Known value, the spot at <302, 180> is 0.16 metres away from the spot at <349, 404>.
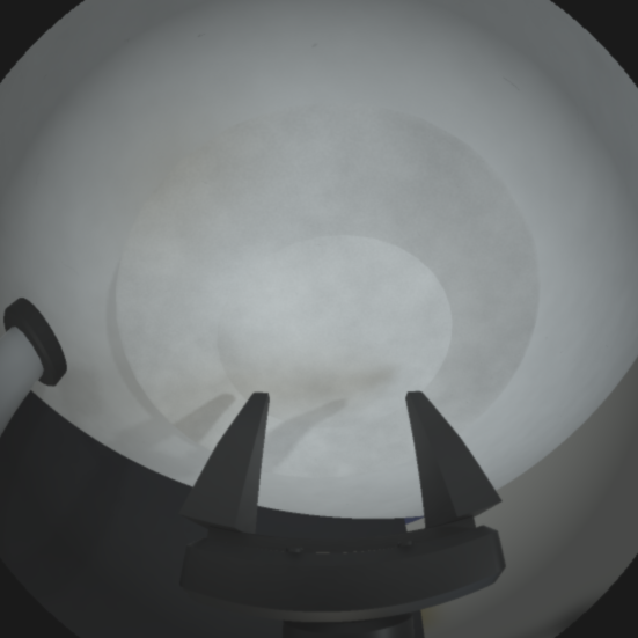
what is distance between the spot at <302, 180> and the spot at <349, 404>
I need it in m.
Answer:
0.16
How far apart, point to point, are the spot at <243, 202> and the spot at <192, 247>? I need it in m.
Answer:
0.034
